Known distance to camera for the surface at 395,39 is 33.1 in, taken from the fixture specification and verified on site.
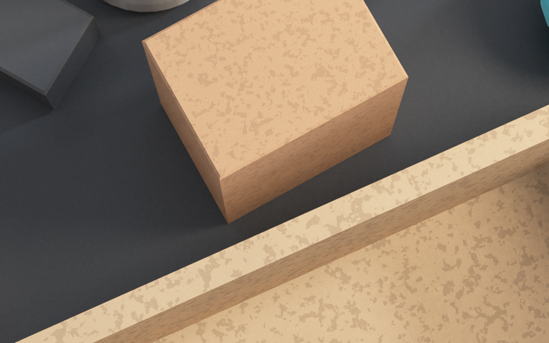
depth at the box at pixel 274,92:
28 in
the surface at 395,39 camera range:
33.1 in
